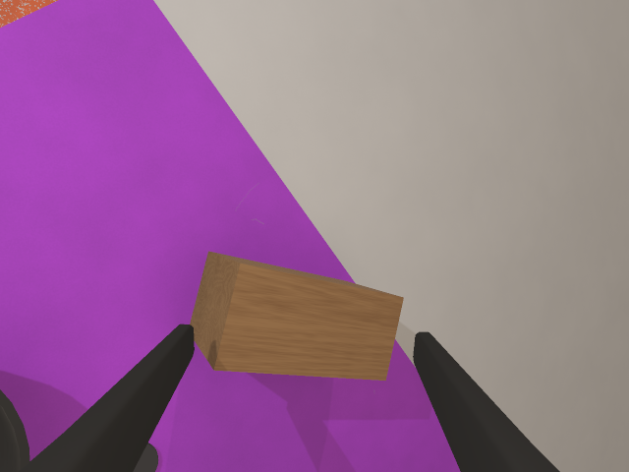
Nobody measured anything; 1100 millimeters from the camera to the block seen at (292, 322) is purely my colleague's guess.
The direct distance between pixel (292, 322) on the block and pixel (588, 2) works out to 434 millimeters.
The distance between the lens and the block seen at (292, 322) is 162 millimeters.
